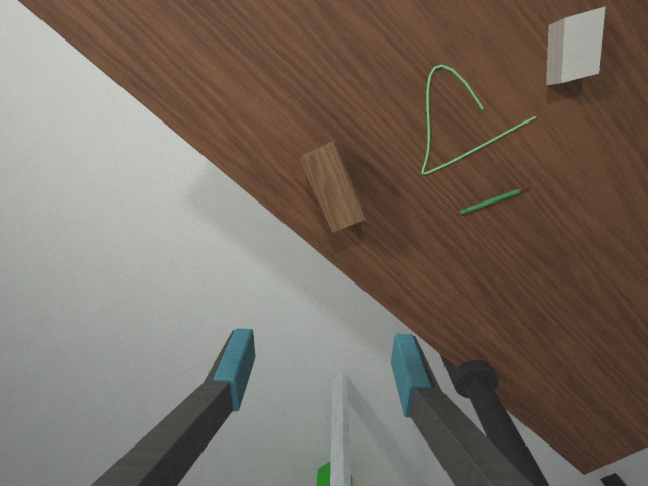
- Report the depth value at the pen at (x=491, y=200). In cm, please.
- 46.6 centimetres.
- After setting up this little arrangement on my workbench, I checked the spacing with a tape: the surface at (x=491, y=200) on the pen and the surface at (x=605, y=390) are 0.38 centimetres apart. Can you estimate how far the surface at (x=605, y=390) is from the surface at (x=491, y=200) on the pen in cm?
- That 0.38 centimetres doesn't fit this picture. I'd estimate 52.1 centimetres.
